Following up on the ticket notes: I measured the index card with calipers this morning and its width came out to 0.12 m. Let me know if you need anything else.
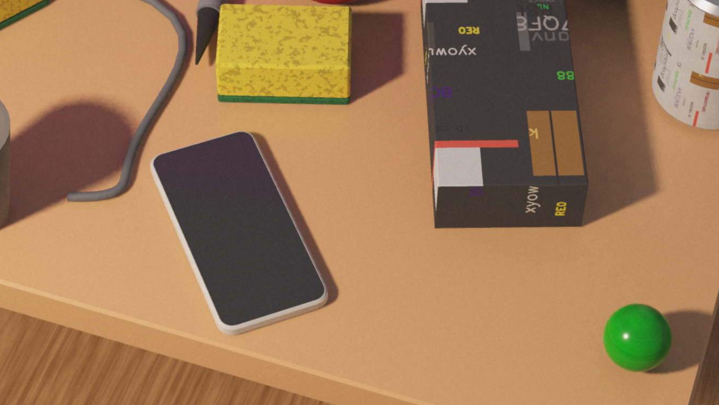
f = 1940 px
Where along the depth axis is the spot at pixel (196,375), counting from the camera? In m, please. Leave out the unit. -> 1.912
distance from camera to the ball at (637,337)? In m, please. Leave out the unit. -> 1.107
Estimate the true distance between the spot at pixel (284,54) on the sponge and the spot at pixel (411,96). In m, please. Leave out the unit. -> 0.09
